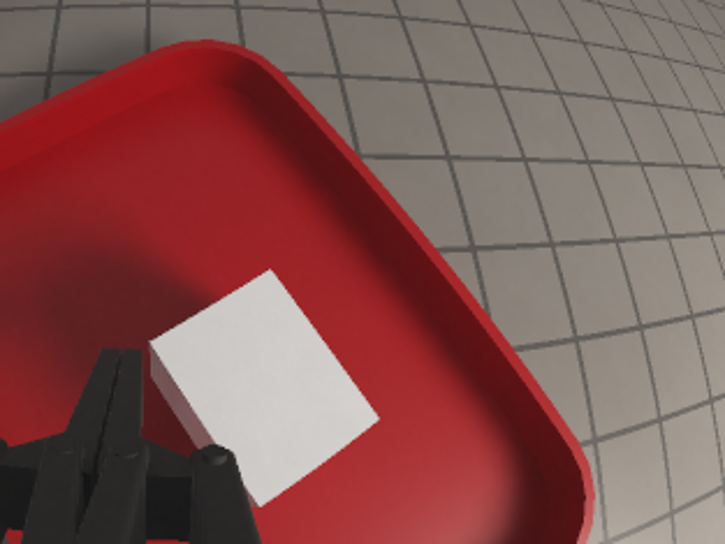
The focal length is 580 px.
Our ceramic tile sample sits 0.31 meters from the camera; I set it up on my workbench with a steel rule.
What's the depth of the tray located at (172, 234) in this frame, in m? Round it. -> 0.21 meters.
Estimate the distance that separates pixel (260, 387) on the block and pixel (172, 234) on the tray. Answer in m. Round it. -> 0.08 meters.
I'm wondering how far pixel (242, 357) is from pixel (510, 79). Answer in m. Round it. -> 0.23 meters.
